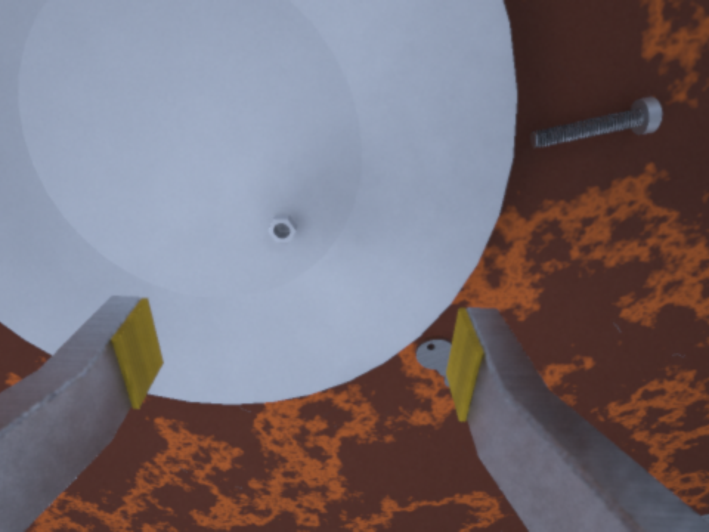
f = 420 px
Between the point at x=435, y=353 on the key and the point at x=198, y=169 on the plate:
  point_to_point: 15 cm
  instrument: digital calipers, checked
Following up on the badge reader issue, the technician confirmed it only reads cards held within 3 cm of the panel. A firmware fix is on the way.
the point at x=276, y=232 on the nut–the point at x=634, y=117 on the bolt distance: 15 cm
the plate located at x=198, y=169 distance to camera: 18 cm
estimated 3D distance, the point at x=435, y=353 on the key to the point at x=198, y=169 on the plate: 15 cm
